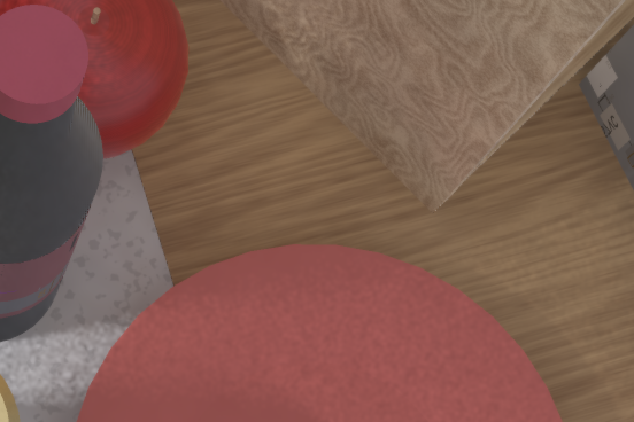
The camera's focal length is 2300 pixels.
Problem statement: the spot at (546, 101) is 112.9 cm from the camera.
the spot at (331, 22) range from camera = 104.8 cm
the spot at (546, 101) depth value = 112.9 cm
